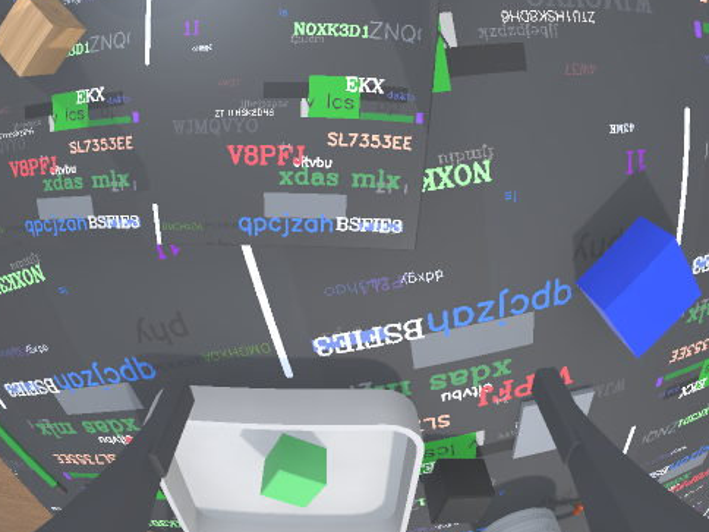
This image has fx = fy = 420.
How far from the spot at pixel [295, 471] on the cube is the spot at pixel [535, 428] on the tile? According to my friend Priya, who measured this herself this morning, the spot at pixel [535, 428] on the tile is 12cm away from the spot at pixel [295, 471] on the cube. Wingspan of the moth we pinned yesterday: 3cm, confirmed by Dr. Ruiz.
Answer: 12cm.
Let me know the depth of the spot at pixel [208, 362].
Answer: Roughly 16.6cm.
